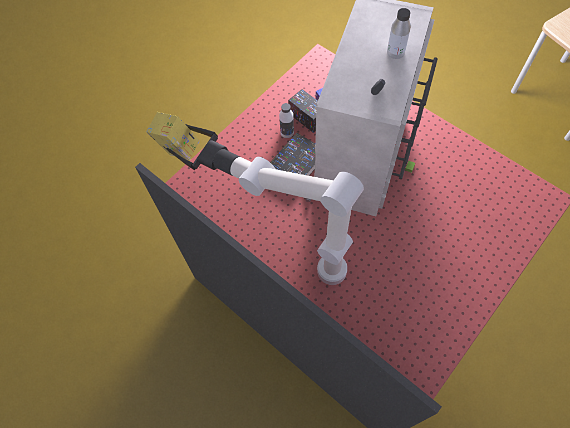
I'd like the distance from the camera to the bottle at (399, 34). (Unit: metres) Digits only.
1.26
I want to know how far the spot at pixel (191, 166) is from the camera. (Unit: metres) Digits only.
1.4
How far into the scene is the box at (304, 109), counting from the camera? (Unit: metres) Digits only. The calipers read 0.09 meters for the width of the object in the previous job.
1.76
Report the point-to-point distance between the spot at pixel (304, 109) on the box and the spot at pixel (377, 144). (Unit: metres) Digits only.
0.5
